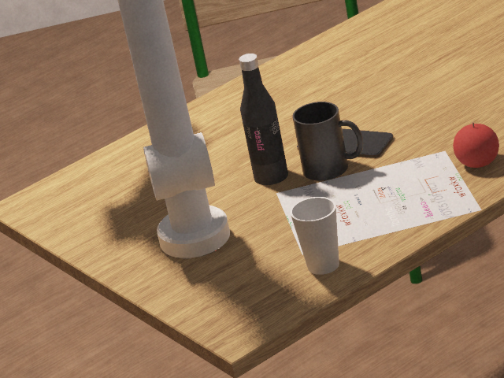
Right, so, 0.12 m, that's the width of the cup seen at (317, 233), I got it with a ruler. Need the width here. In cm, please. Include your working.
Real span = 12.0 cm (your figure)
Answer: 12.0 cm
